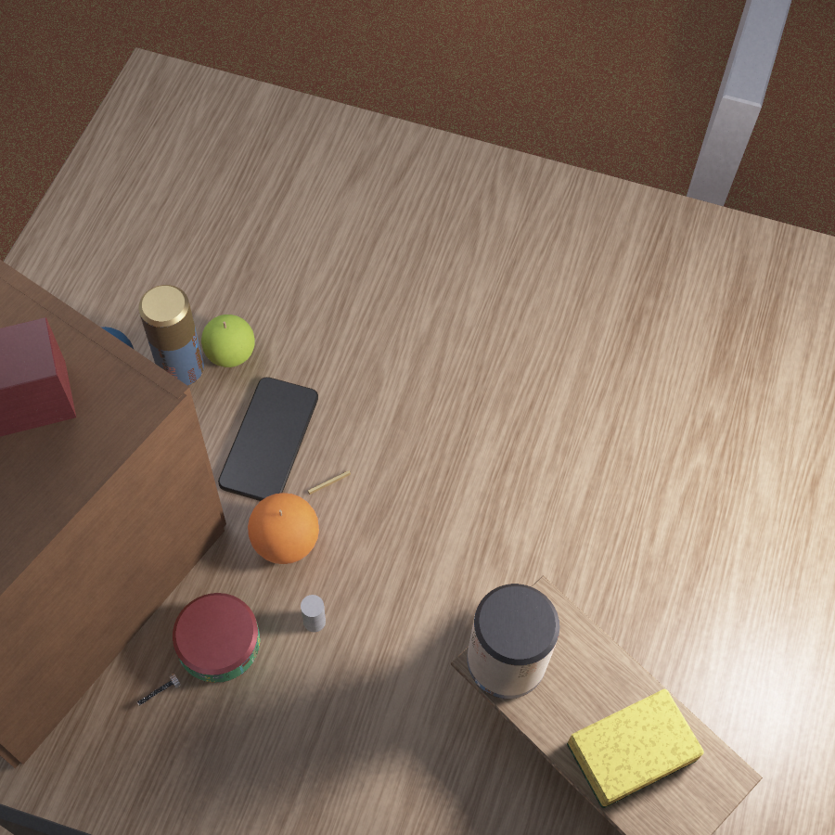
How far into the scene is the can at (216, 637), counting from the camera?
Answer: 4 ft
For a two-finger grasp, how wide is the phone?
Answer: 0.2 ft
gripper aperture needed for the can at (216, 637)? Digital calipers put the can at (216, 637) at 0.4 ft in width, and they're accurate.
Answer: 0.4 ft
